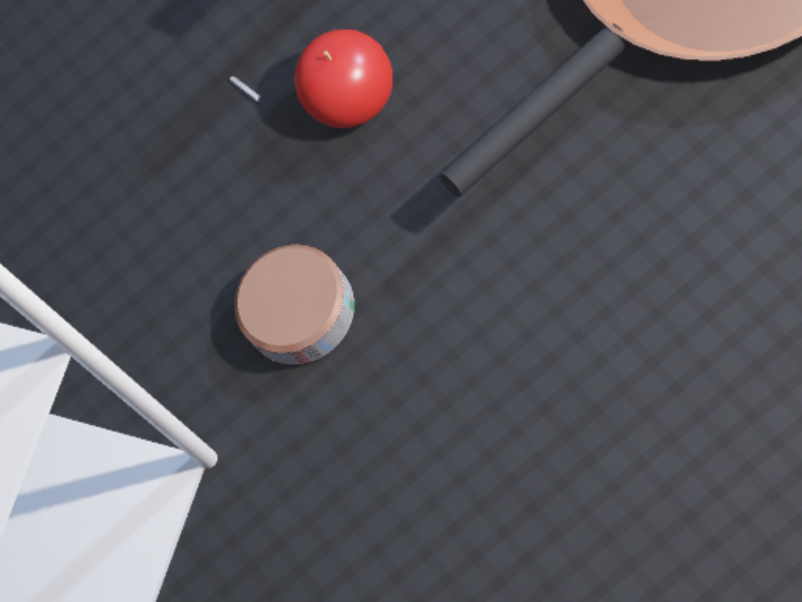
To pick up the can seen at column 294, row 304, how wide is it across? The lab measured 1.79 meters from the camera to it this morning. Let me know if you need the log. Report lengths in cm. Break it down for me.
Distance from the camera = 179.0 cm (from the question)
Endpoints: (253, 262), (335, 344)
Size in the image = √((335 - 253)² + (344 - 262)²) = 116 px
Focal length ≈ 2430 px
True size = distance from the camera × size in the image / focal length = 179.0 × 116 / 2430 = 8.5 cm
